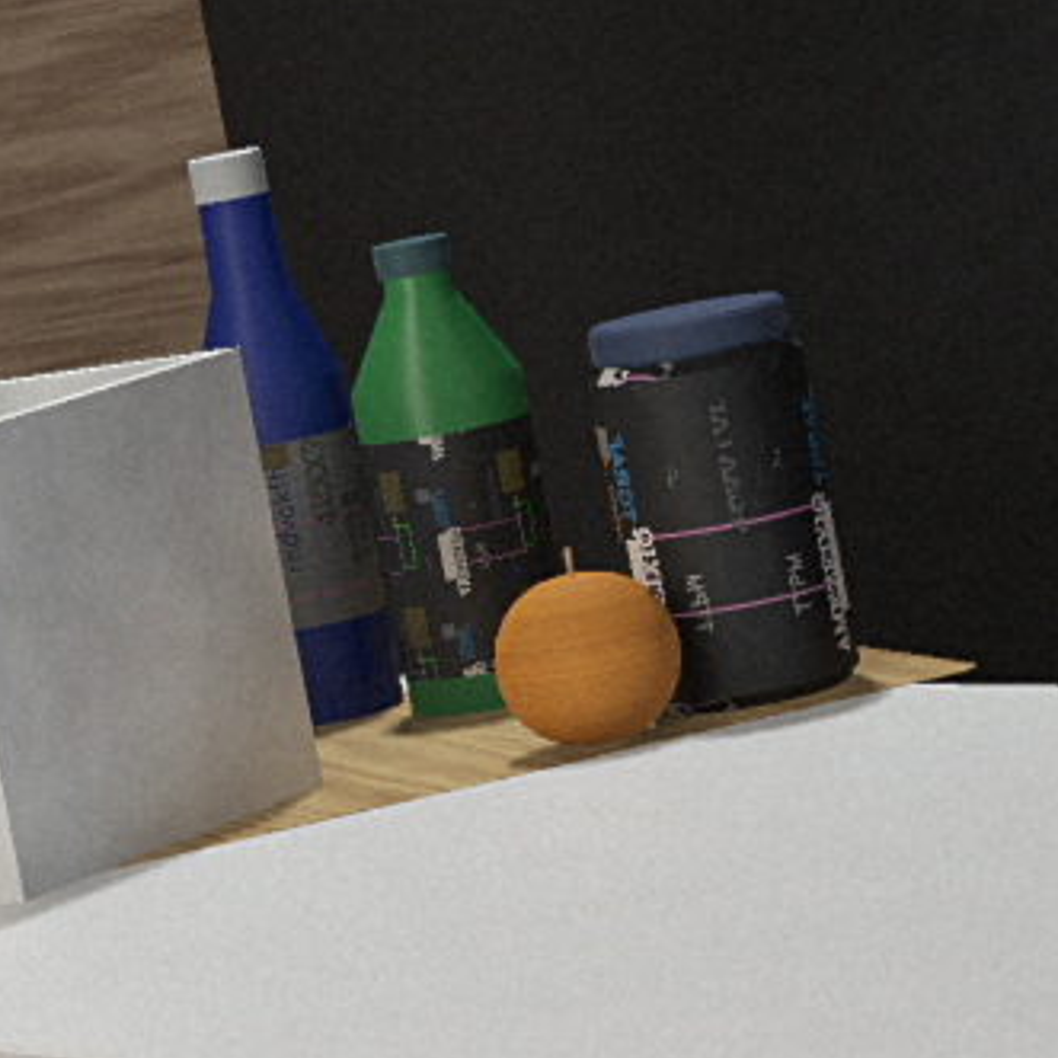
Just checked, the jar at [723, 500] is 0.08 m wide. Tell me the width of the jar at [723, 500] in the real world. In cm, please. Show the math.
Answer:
Physical size ≈ 8.0 cm (from the question)
So the width is 8.0 cm.
